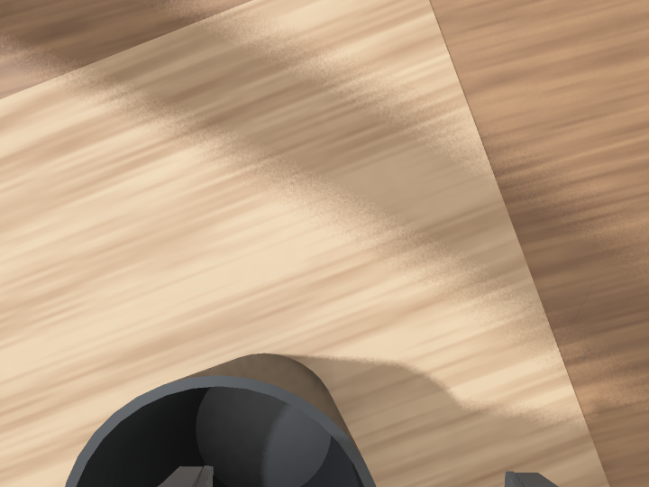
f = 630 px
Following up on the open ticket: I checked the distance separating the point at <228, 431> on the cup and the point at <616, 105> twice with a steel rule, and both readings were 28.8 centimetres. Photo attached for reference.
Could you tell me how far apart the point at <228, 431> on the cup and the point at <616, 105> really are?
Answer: 28.8 centimetres
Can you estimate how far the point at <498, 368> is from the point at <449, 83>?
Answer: Straight line: 16.4 centimetres.
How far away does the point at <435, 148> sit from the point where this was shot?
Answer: 35.5 centimetres from the camera.
